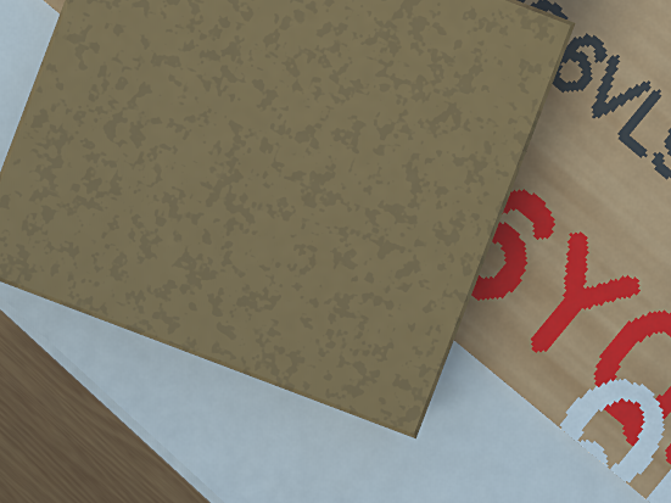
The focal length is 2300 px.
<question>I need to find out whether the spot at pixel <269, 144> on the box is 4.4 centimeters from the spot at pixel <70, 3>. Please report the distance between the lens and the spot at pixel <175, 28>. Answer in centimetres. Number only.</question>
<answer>40.6</answer>
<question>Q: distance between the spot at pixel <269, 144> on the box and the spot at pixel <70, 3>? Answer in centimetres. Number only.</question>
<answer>4.3</answer>
